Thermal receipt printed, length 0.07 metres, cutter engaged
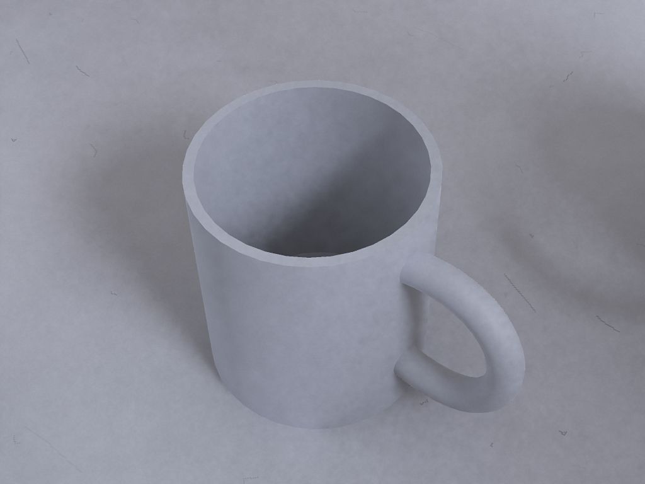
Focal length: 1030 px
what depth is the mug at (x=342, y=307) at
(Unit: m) 0.26
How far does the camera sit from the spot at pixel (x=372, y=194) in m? 0.32
